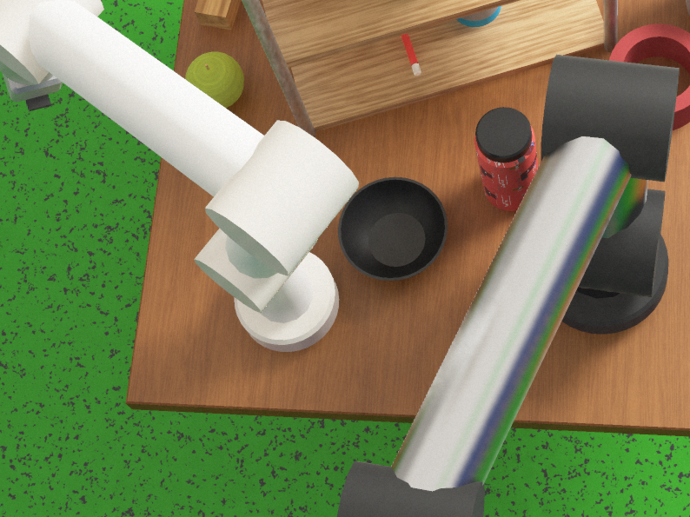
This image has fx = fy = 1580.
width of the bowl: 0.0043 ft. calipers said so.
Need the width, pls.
Roughly 0.4 ft. The 0.0043 ft figure must have the wrong number or unit.

